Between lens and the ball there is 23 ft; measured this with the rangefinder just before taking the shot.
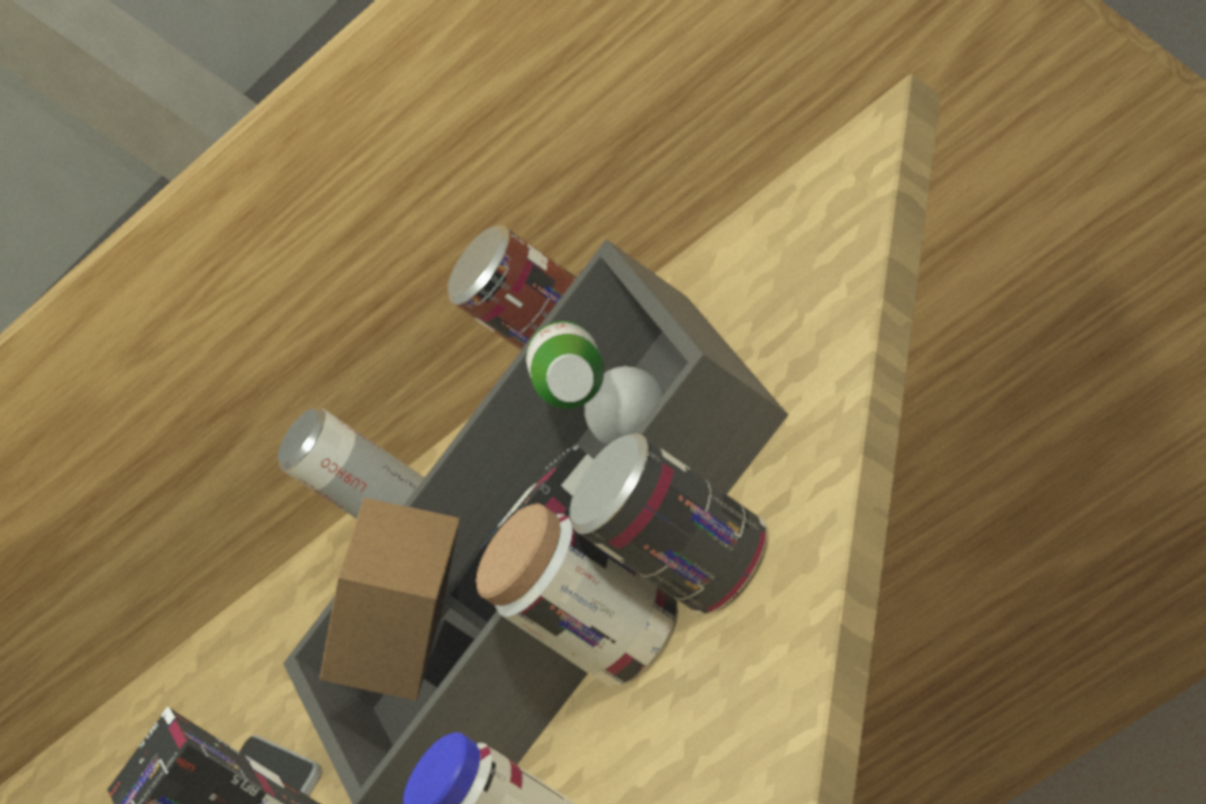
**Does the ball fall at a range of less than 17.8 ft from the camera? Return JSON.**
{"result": false}

